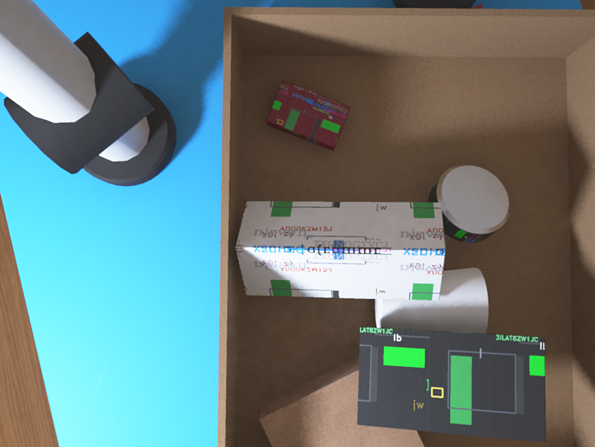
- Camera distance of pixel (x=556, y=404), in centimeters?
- About 67.6 cm
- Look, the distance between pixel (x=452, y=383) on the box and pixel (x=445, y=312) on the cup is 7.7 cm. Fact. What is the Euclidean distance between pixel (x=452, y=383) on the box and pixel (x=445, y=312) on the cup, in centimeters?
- 7.7 cm
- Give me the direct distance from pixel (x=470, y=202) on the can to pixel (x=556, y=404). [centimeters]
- About 26.2 cm
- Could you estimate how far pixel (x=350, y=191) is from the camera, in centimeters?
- About 70.4 cm
